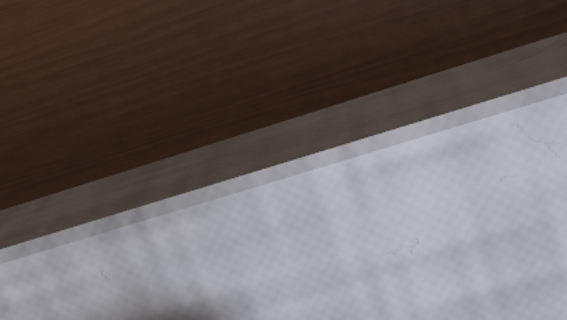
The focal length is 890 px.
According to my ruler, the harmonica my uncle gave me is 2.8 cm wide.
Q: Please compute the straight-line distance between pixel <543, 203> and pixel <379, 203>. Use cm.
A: The vector from pixel <543, 203> to pixel <379, 203> has a length of 2.6 cm.
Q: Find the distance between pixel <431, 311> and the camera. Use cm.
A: The distance from the camera to pixel <431, 311> is 15.4 cm.
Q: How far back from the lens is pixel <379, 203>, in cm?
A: The z-distance from the camera to pixel <379, 203> is 14.8 cm.
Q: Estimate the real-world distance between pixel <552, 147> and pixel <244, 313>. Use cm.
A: In the real scene, pixel <552, 147> and pixel <244, 313> are separated by 5.8 cm, point to point.
